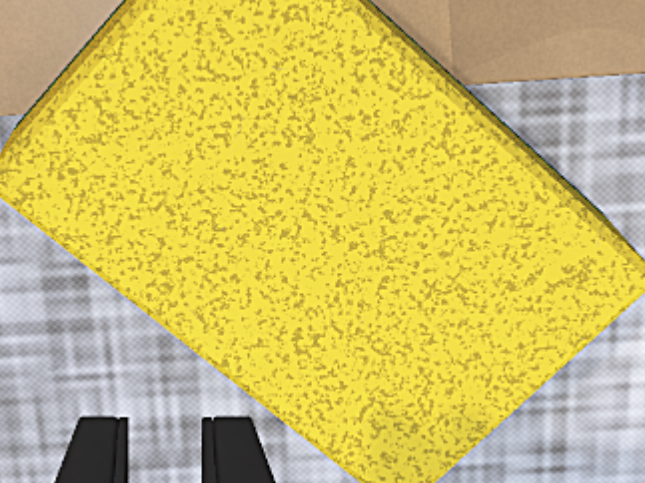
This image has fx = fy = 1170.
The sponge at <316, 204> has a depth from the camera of 221 millimetres.
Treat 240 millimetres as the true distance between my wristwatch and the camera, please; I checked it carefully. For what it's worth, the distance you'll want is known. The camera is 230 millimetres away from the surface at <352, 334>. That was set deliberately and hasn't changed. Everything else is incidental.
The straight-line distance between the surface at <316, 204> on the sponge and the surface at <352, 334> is 28 millimetres.
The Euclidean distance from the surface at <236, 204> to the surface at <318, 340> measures 32 millimetres.
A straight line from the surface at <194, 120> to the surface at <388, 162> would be 36 millimetres long.
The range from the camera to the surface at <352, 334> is 230 millimetres.
